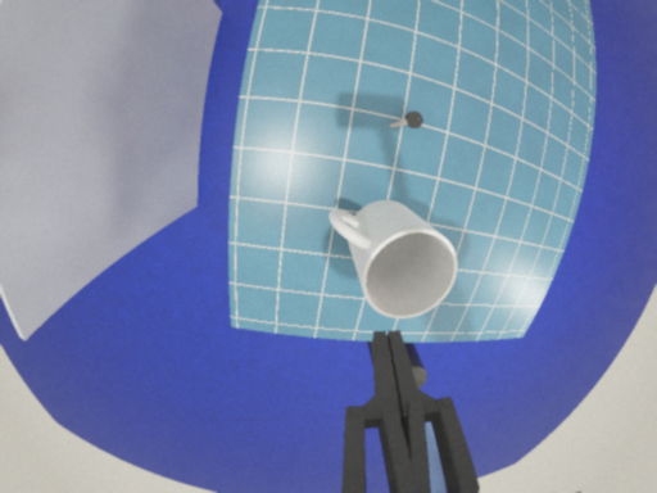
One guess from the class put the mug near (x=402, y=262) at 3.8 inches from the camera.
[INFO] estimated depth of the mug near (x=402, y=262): 12.6 inches.
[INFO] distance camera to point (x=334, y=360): 49.4 inches.
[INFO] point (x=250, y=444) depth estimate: 64.8 inches.
